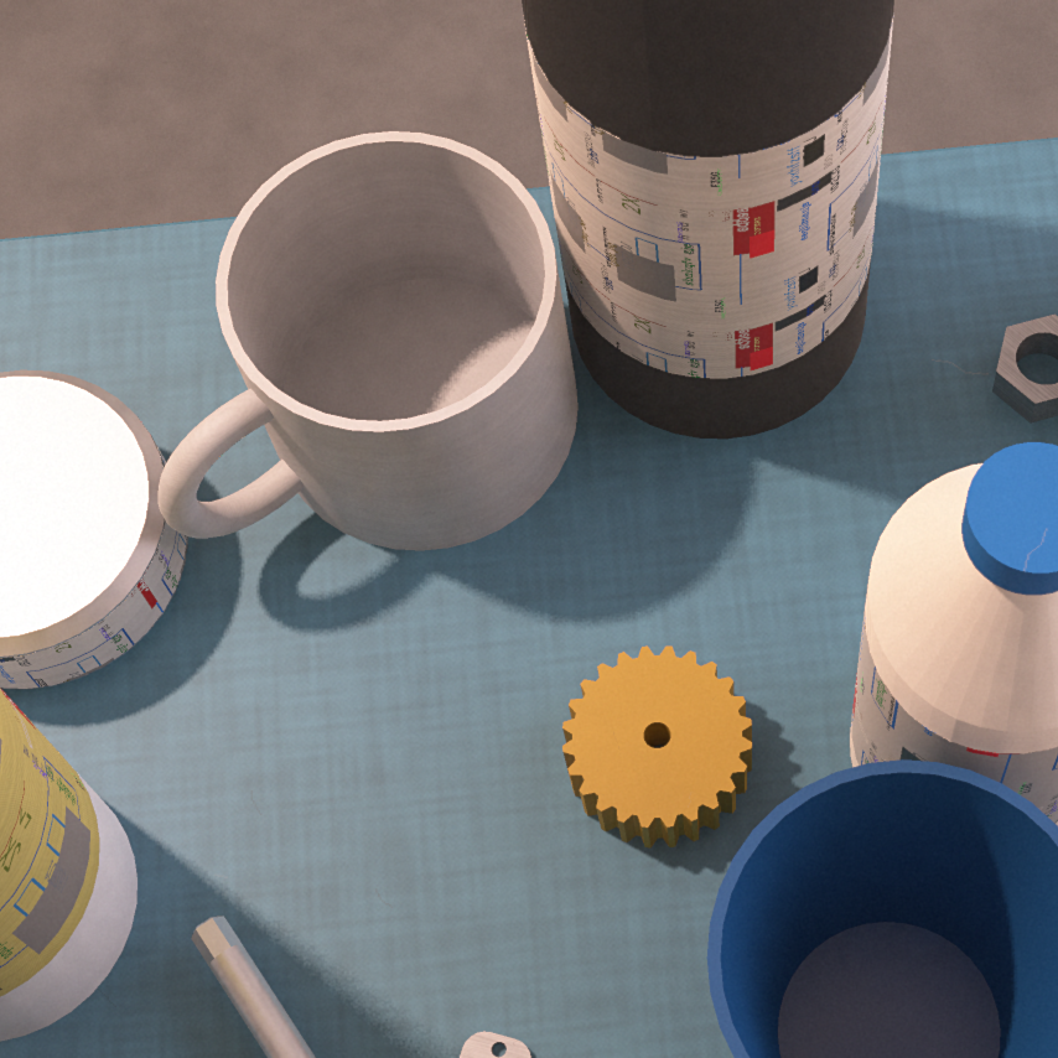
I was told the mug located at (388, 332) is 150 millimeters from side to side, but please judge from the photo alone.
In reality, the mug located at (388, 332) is 92 millimeters wide.
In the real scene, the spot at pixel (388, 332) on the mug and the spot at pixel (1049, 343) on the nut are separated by 194 millimeters, point to point.
